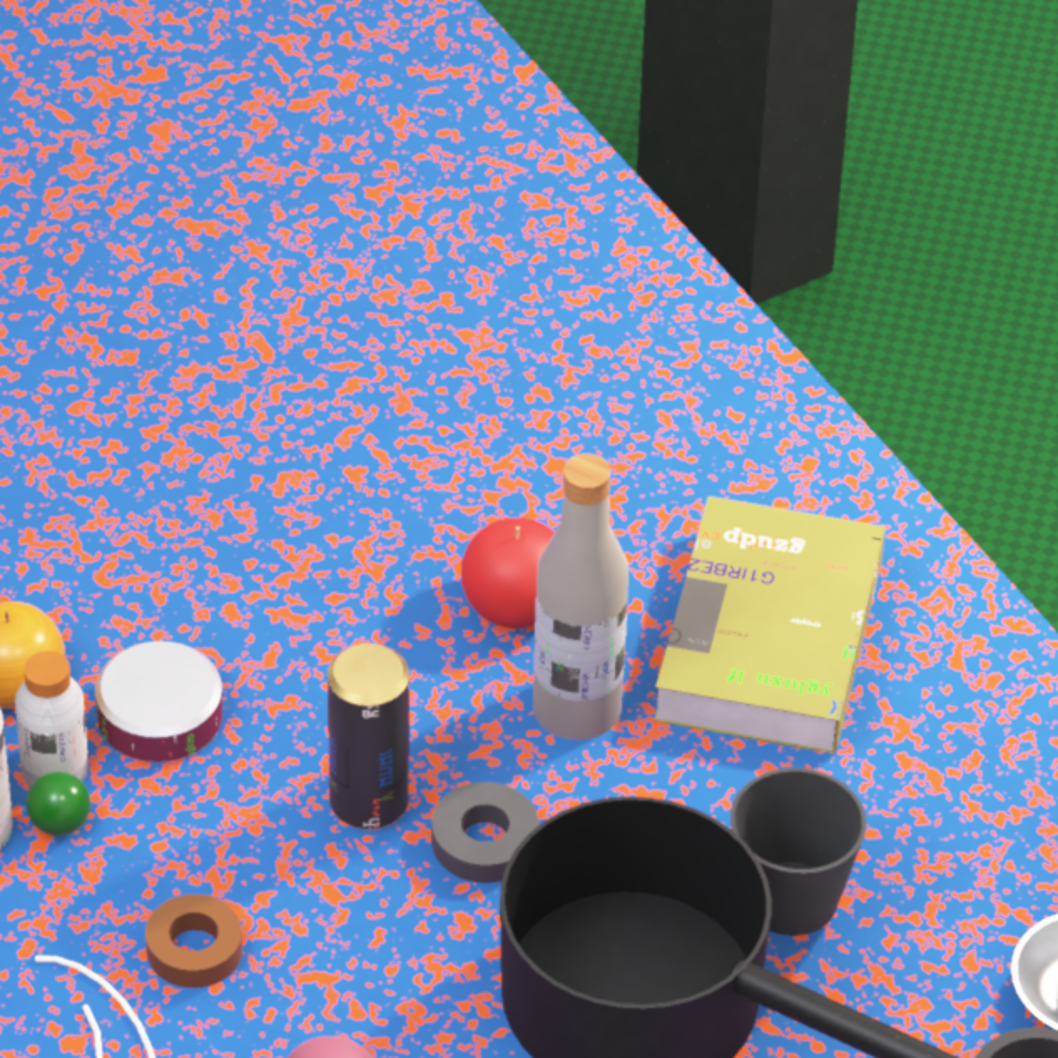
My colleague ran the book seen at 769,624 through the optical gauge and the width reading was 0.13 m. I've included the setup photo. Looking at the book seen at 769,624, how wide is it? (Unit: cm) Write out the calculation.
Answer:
Actual size ≈ 13.0 cm, as given
Answer: 13.0 cm
